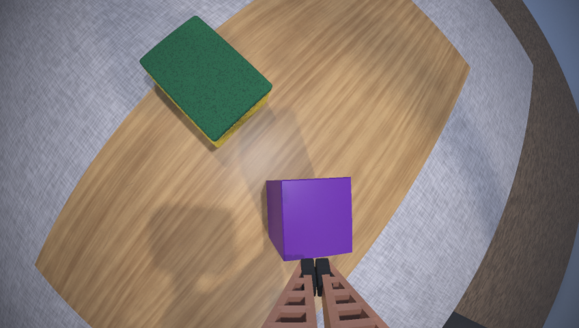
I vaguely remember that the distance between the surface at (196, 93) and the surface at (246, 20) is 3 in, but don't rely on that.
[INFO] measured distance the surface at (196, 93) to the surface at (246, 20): 4 in
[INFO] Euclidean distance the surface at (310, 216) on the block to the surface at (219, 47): 6 in
